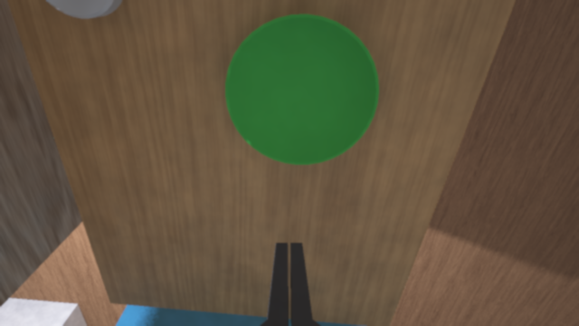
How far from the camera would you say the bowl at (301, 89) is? 13.8 inches
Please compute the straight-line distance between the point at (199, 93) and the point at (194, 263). 11.4 inches
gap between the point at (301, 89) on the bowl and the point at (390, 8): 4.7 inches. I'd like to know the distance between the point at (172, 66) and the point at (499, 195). 59.1 inches
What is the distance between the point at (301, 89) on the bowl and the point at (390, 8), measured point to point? 4.7 inches
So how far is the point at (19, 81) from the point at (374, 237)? 26.5 inches
